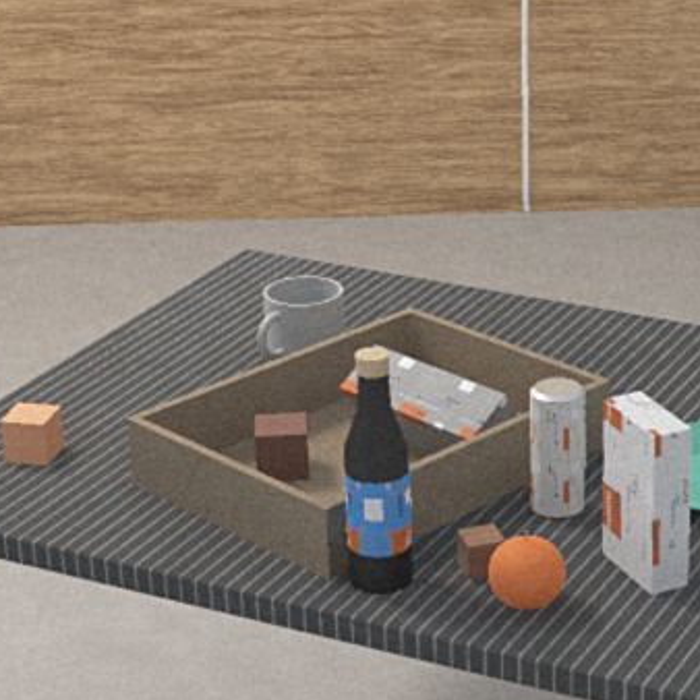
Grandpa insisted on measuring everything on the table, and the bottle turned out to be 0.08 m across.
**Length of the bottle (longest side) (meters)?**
0.32 m

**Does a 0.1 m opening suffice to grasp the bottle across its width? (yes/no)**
yes

